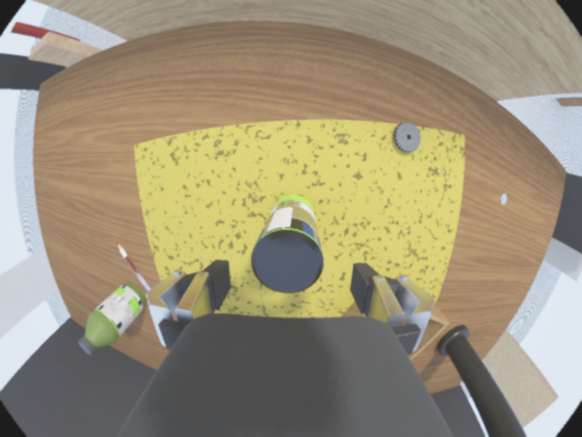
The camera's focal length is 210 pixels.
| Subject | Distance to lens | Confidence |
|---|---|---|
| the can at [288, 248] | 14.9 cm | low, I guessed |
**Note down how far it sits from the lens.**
14.2 cm

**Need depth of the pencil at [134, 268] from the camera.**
31 cm

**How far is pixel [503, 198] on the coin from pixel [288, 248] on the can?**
40.3 cm

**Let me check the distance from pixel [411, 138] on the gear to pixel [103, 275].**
62.7 cm

